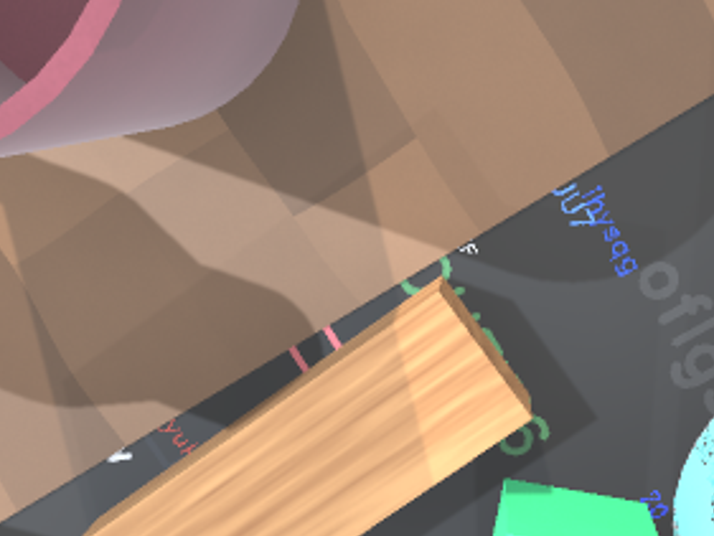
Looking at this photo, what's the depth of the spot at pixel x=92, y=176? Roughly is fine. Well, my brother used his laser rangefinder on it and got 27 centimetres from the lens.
27 centimetres

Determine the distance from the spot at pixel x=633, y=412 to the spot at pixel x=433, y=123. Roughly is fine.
8 centimetres

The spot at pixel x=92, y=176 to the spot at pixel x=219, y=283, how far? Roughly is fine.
4 centimetres

